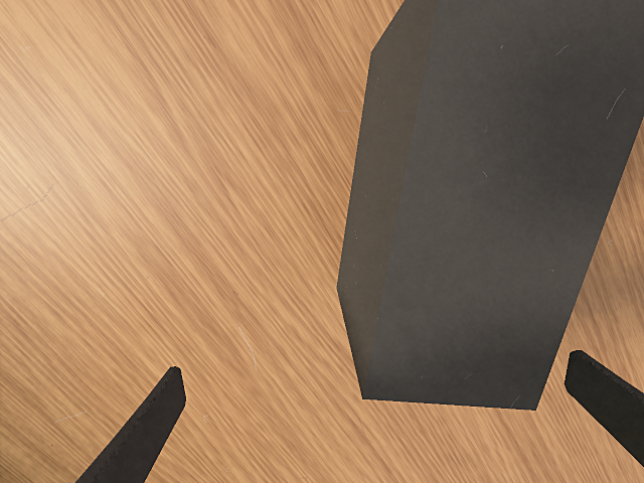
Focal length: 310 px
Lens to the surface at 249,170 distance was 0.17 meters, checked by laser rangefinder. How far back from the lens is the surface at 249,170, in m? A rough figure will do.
0.17
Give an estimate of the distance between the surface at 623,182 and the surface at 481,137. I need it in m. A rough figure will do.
0.17
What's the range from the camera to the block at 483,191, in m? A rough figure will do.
0.09
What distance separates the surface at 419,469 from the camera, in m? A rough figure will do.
0.23
